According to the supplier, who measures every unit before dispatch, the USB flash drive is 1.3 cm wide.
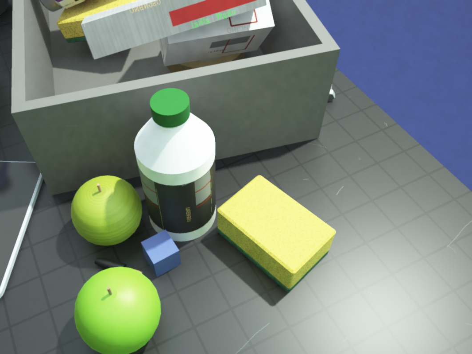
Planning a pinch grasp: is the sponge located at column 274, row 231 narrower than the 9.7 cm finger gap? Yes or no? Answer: yes
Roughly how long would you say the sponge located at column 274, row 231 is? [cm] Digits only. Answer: 9.5
